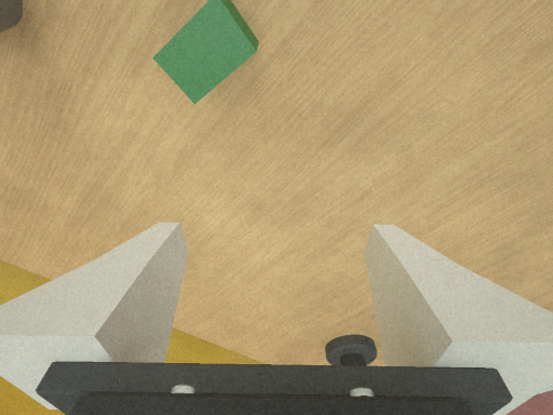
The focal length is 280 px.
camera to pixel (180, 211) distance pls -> Maybe 318 mm.
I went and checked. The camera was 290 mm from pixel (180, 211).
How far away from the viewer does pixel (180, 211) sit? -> From what you told me, 290 mm.
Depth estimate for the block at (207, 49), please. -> 168 mm.
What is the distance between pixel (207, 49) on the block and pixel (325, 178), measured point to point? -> Straight line: 148 mm.
